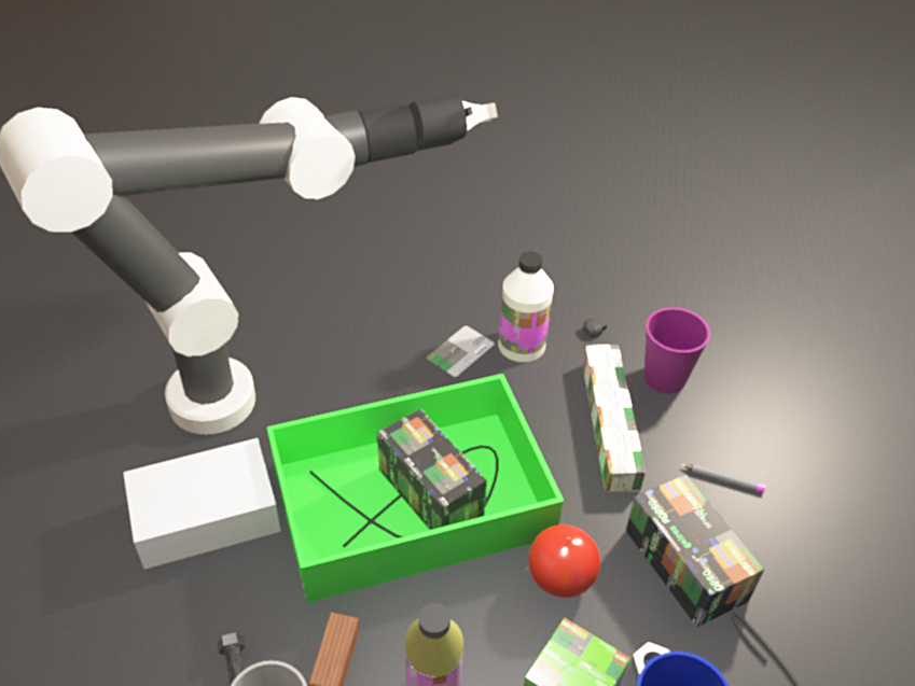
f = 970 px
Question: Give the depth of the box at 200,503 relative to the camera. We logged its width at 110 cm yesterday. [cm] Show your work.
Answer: 110 cm can't be right, so I'll go by the picture.
Physical size ≈ 11.3 cm
Endpoints: (186, 457), (212, 550)
Apparent size = √((212 - 186)² + (550 - 457)²) = 97 px
Depth = focal length · physical size / apparent size = 970 · 11.3 / 97 = 113.0 cm
